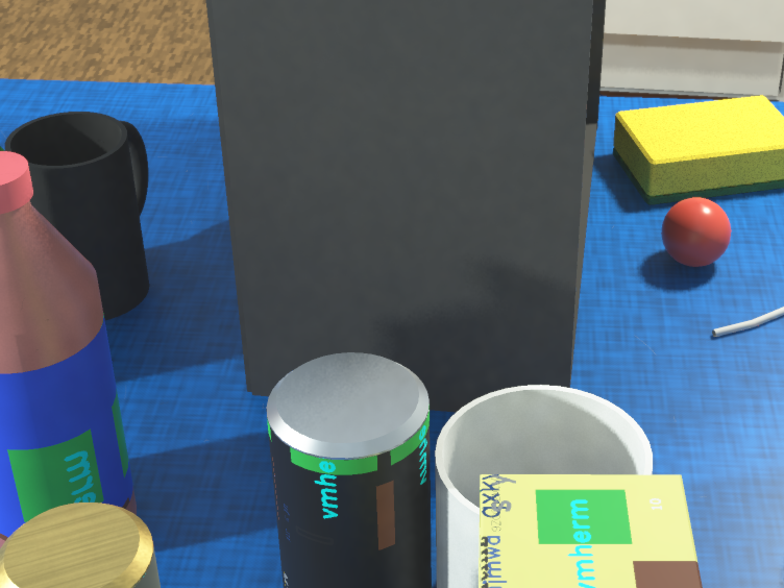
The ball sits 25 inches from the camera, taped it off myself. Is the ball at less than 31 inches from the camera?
yes
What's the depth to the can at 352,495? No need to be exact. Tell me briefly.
It's 16 inches away.
